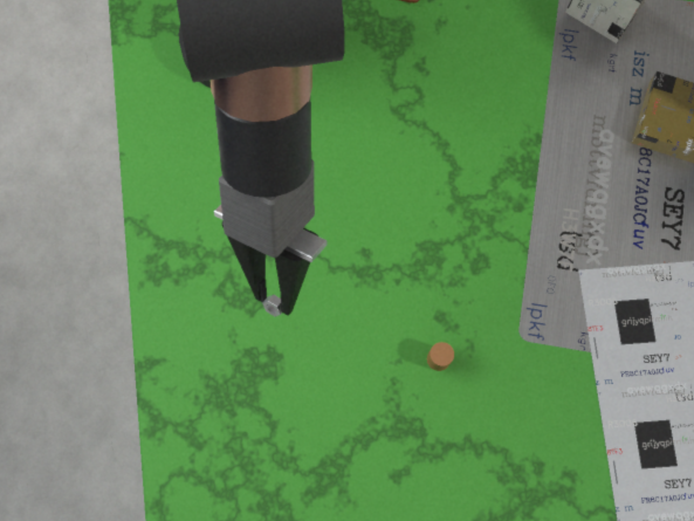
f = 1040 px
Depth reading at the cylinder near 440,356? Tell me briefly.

Roughly 106 centimeters from the viewpoint.

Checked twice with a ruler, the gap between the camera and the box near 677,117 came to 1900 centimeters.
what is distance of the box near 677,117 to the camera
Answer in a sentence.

About 114.3 centimeters, going by the photo. Is 1900 centimeters a typo?

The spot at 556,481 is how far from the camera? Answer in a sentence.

It's roughly 106.1 centimeters from the lens.

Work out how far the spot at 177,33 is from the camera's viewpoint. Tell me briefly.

Close to 118.2 centimeters.

